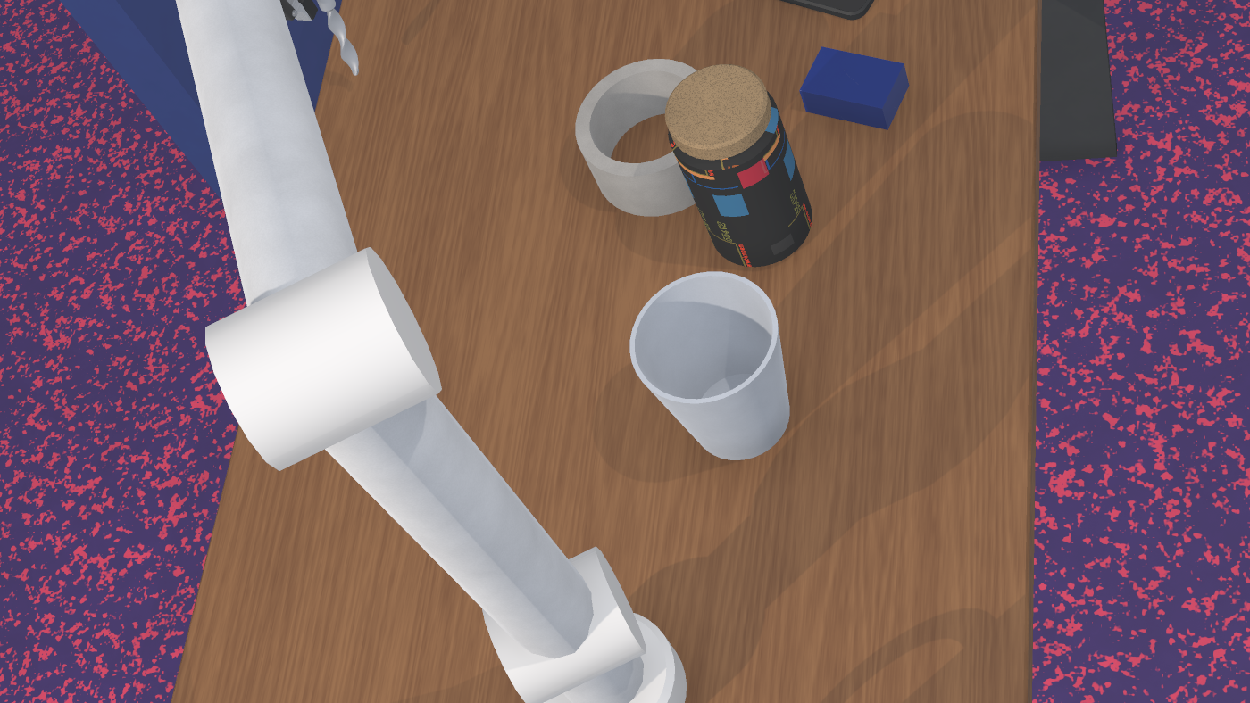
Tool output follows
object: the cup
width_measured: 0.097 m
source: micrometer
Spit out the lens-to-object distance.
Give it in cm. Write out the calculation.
Actual span ≈ 9.7 cm (given)
Edges: (660, 291), (786, 426)
Span in pixels = sqrt((786 - 660)^2 + (426 - 291)^2) = 185 px
Focal length ≈ 1860 px
Distance = focal length * actual span / span in pixels = 1860 * 9.7 / 185 = 97.5 cm
